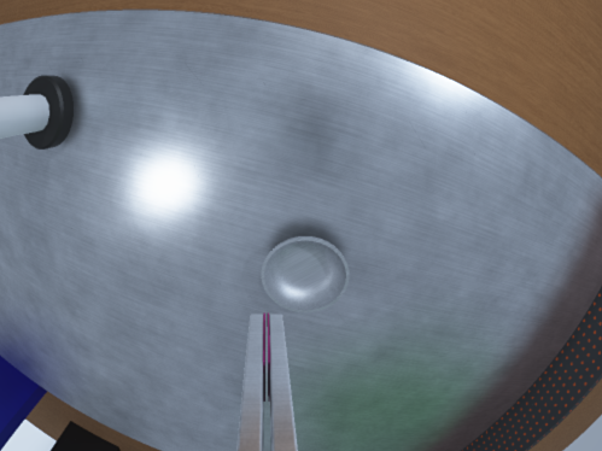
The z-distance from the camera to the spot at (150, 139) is 252 mm.
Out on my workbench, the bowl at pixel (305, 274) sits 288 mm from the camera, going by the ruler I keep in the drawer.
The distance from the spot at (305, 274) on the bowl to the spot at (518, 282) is 266 mm.
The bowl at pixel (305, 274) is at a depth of 288 mm.
